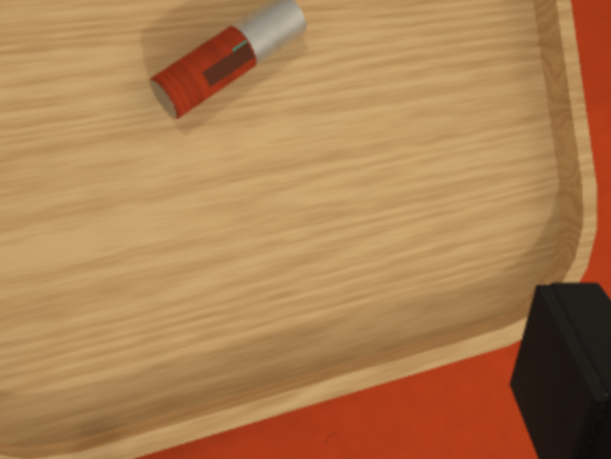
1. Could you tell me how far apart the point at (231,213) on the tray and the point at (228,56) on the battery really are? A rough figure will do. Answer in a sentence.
From the point at (231,213) on the tray to the point at (228,56) on the battery it is 0.05 m.
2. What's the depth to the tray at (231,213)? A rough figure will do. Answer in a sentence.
The tray at (231,213) sits 0.24 m from the camera.
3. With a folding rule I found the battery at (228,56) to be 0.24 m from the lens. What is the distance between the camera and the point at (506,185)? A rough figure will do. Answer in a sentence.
The scene depth at the point at (506,185) is 0.3 m.
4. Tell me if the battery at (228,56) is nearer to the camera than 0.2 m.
No.
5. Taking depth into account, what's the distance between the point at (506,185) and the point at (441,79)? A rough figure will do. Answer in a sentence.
A straight line from the point at (506,185) to the point at (441,79) would be 0.05 m long.
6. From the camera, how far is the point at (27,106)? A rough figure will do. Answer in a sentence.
Relative to the camera, the point at (27,106) sits at a depth of 0.23 m.
